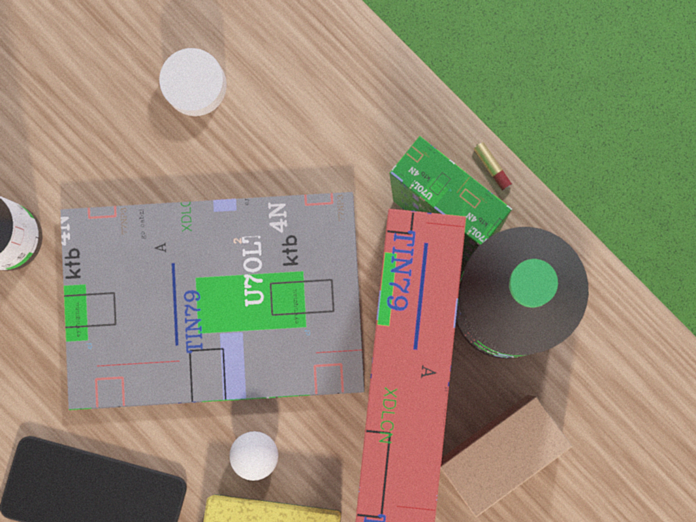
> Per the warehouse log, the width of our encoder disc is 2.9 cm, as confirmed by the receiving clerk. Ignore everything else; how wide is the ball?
3.9 cm
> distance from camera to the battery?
124 cm
